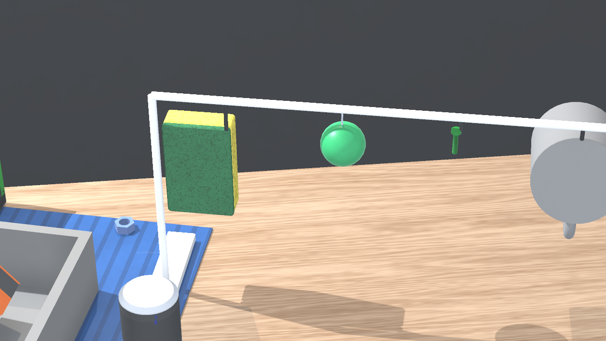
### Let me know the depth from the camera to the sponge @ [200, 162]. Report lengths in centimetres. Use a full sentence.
The scene depth at the sponge @ [200, 162] is 137 centimetres.

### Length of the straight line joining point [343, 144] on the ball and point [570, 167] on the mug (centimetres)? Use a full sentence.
Taking depth into account, point [343, 144] on the ball and point [570, 167] on the mug are 21 centimetres apart.

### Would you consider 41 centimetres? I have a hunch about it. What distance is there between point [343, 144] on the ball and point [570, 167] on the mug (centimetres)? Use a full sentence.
As the crow flies, point [343, 144] on the ball to point [570, 167] on the mug is 21 centimetres.

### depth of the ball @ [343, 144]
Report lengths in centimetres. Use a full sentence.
The depth of the ball @ [343, 144] is 132 centimetres.

